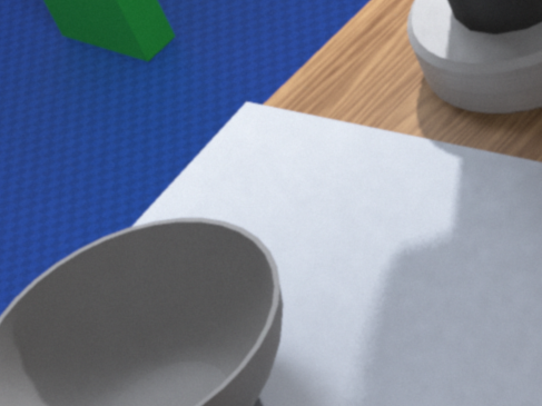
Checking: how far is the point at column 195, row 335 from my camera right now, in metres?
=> roughly 1.33 m
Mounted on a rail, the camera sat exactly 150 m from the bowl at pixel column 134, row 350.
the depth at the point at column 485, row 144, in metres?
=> roughly 1.37 m
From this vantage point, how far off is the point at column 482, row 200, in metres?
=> roughly 1.34 m
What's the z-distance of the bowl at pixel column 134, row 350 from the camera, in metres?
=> About 1.33 m, going by the photo. Is 150 m a typo?
